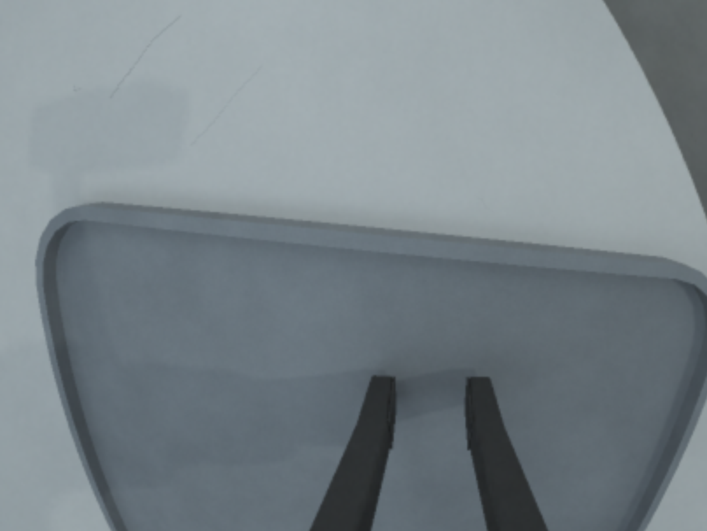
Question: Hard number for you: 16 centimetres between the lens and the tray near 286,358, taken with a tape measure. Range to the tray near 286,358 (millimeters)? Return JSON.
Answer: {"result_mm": 160}

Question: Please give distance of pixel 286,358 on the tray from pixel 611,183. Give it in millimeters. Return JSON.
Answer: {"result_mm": 136}

